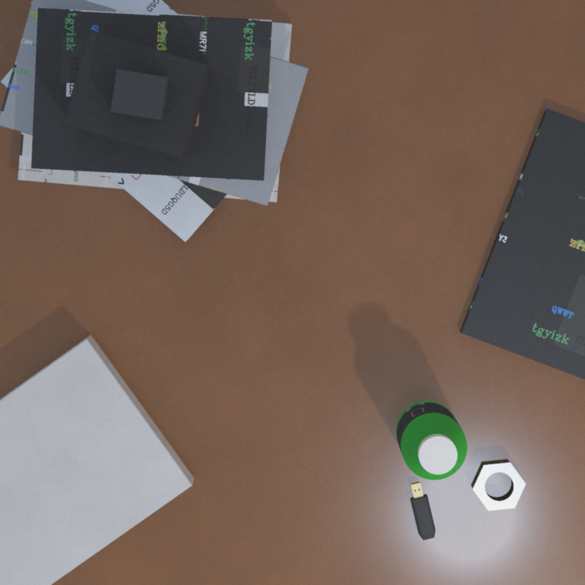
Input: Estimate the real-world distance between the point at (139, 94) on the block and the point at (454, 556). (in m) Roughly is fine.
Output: 0.5 m
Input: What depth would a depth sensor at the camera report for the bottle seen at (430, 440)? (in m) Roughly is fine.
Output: 1.5 m
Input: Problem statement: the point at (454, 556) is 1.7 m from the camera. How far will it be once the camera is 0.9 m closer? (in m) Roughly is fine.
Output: 0.8 m
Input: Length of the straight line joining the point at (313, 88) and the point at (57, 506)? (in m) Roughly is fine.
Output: 0.4 m
